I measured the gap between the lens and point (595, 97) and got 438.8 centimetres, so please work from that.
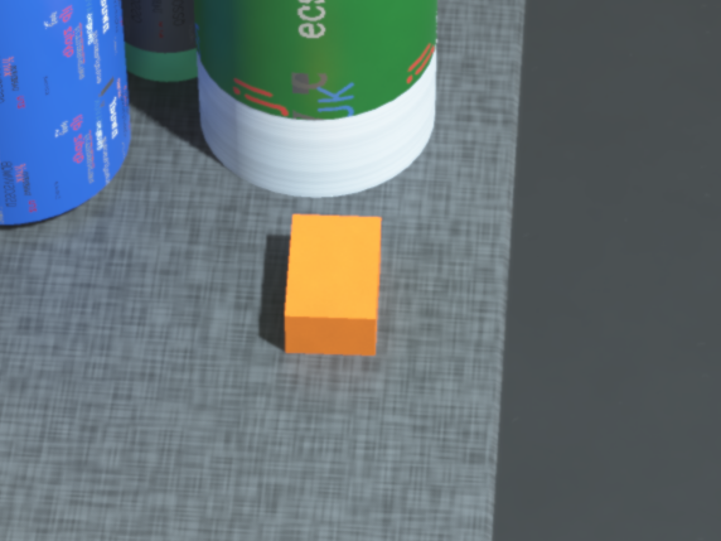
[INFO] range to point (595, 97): 438.8 centimetres
